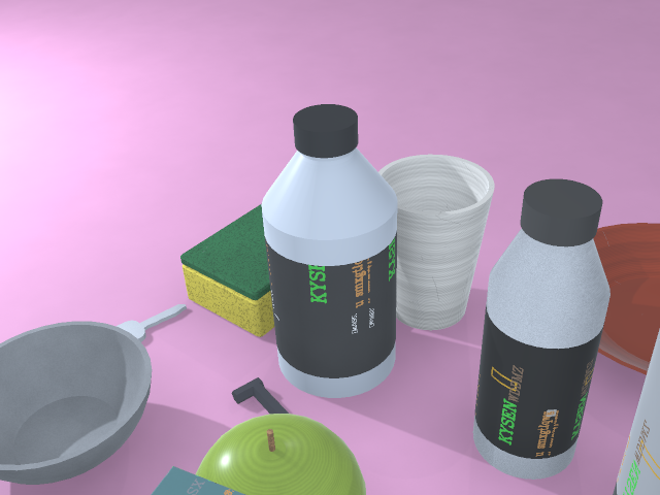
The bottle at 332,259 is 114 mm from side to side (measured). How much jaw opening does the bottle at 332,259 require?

According to the information above, 114 mm.

